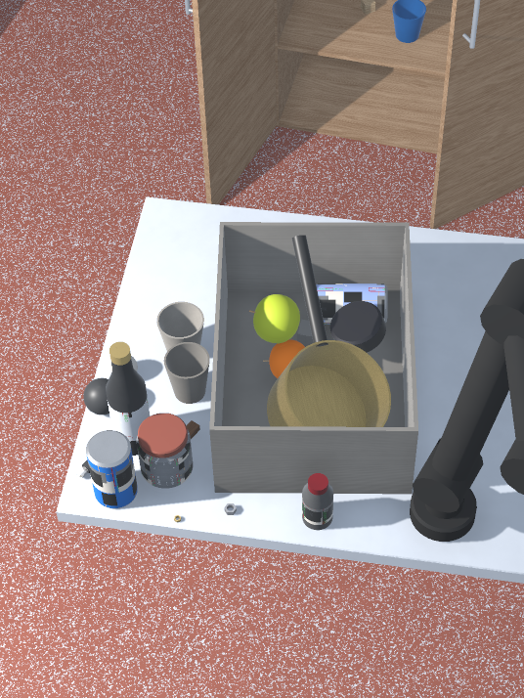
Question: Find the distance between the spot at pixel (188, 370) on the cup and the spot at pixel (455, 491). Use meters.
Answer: 0.51

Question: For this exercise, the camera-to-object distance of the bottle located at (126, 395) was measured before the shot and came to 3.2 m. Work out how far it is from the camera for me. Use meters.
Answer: 3.2

